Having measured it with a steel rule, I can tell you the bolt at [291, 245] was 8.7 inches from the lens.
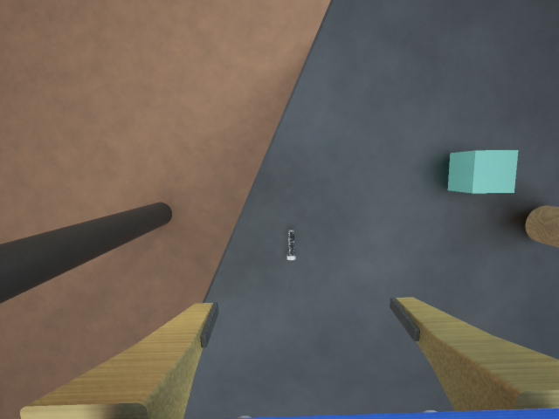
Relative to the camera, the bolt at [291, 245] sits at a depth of 8.7 inches.
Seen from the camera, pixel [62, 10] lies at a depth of 40.1 inches.
